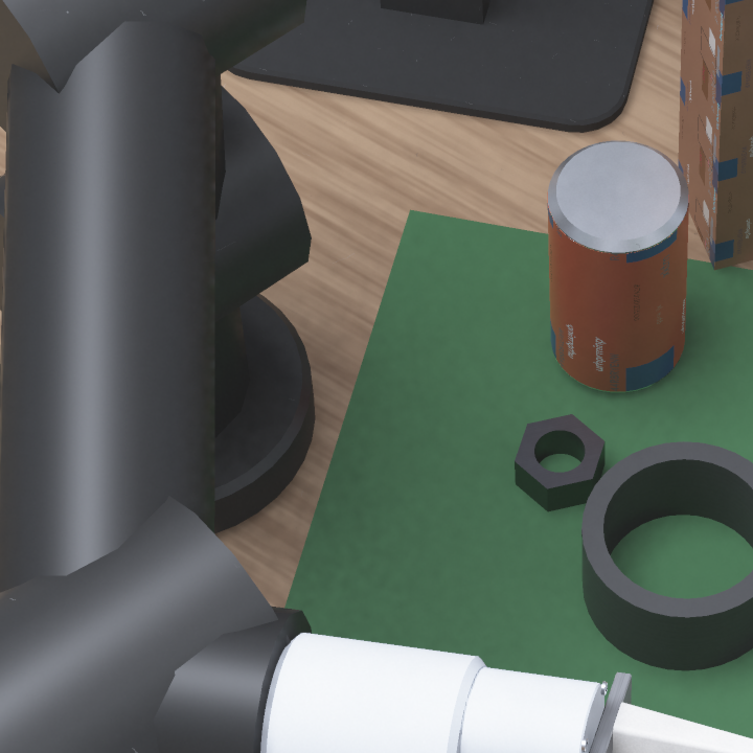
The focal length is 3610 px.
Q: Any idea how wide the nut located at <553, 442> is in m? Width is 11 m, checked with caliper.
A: Roughly 0.04 m. The 11 m figure must have the wrong number or unit.
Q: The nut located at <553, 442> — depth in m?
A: 1.73 m
